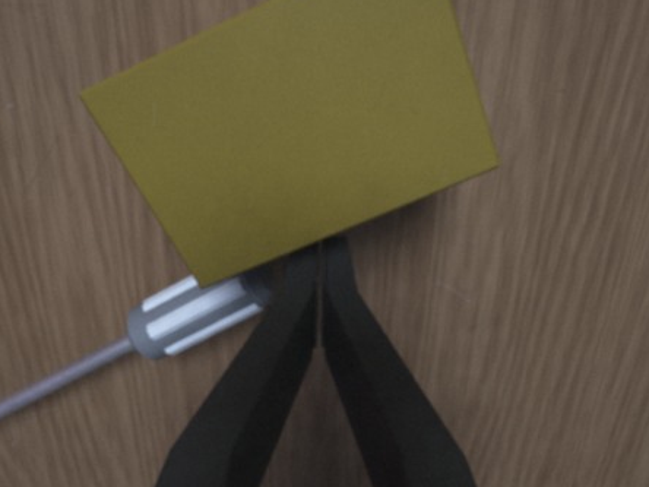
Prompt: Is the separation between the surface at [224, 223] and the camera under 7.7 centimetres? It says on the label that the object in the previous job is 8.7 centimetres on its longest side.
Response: no

